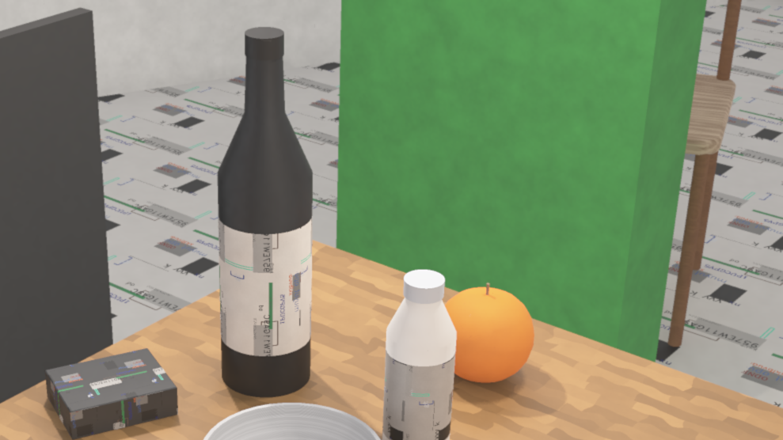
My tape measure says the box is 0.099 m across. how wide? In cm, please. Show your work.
Real size = 9.9 cm (as stated)
No estimate is needed, so the answer is 9.9 cm.
